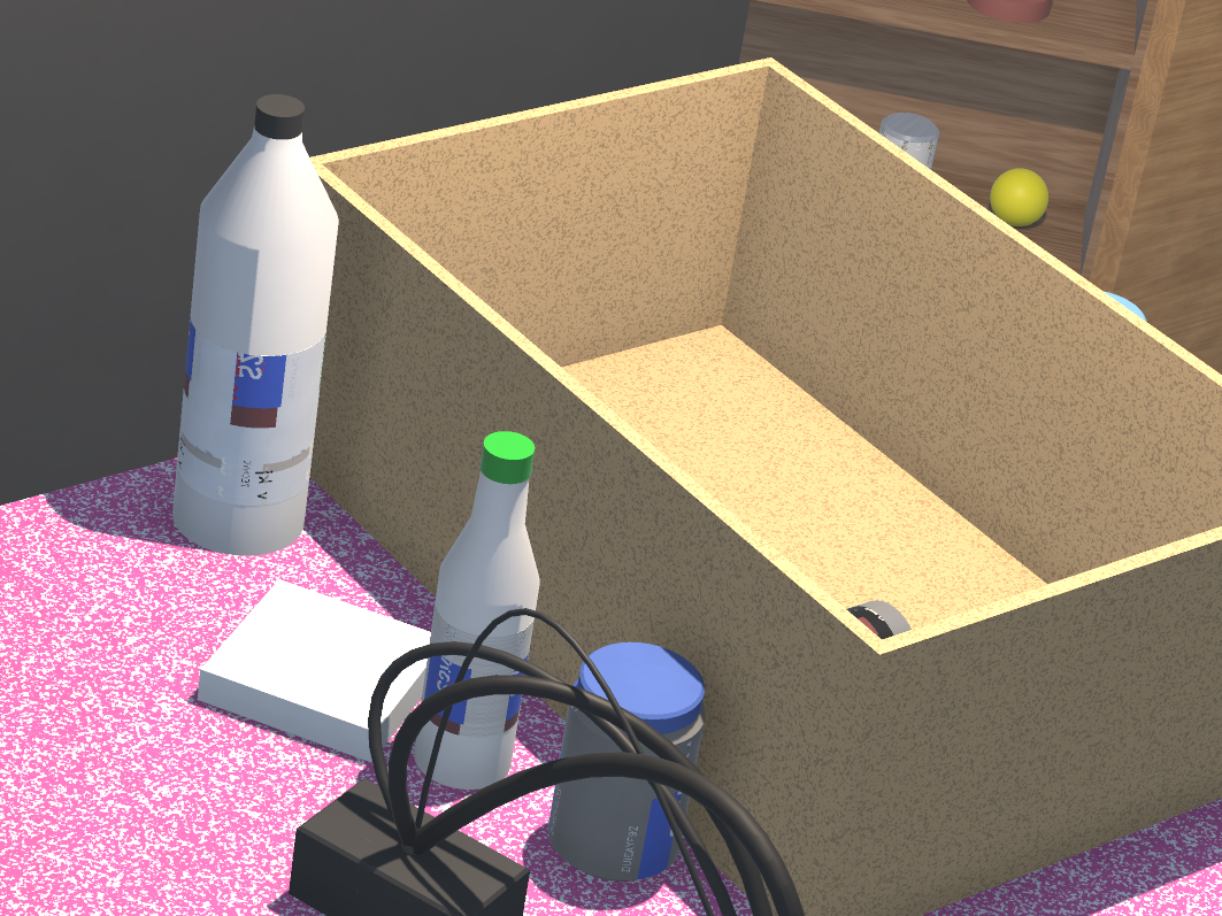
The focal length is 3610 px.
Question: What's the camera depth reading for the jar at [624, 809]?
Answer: 6.9 feet from the camera.

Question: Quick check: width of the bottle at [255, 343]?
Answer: About 0.3 feet across.

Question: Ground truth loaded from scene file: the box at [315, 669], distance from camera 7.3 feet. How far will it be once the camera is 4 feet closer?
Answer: That comes to 3.3 feet.

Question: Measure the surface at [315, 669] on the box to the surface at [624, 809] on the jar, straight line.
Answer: I get 0.8 feet.

